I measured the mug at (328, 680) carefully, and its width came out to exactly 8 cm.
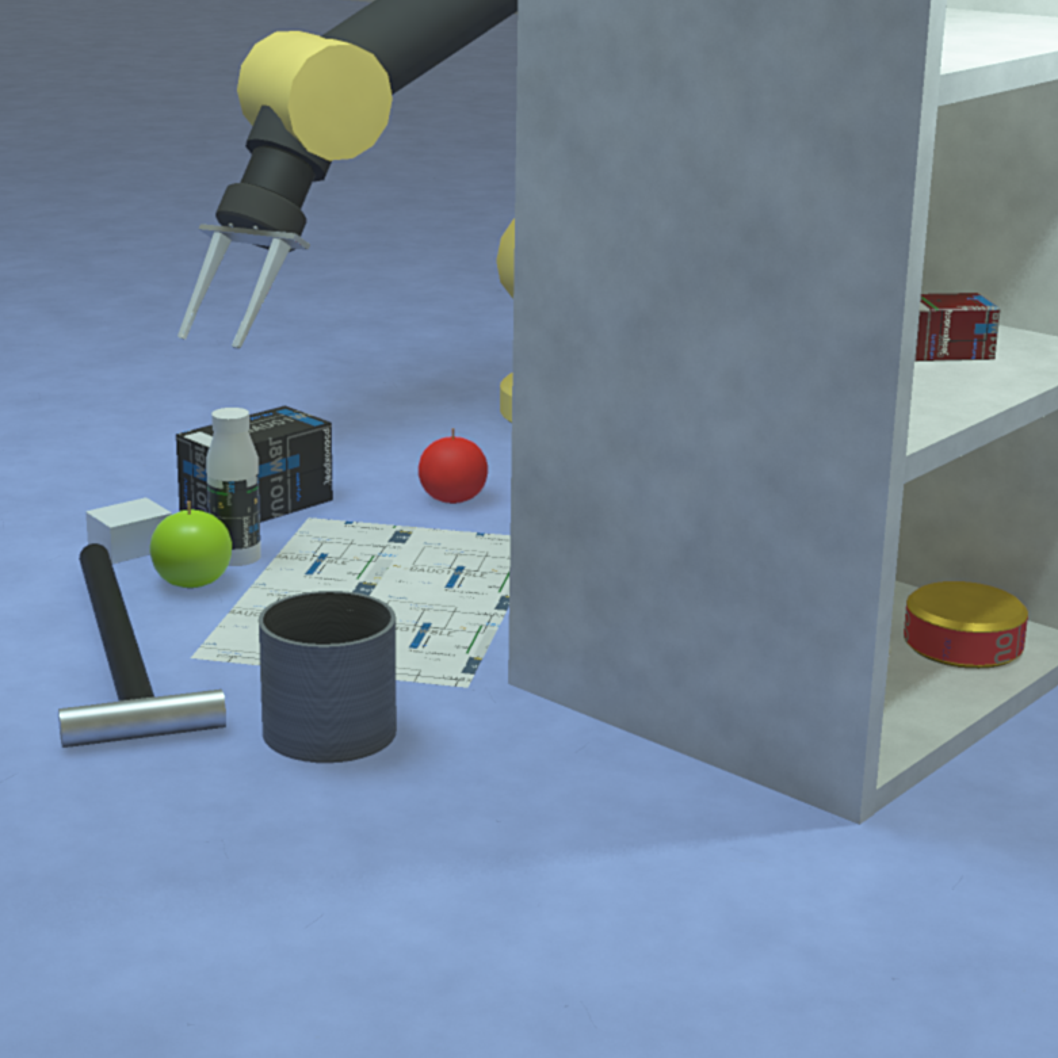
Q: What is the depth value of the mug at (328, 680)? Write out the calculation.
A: True size = 8.0 cm (from the question)
Opposite edges: (260, 676), (396, 676)
Apparent size = 396 - 260 = 136 px
Focal length ~ 1910 px
Depth = focal length * true size / apparent size = 1910 * 8.0 / 136 = 112.4 cm
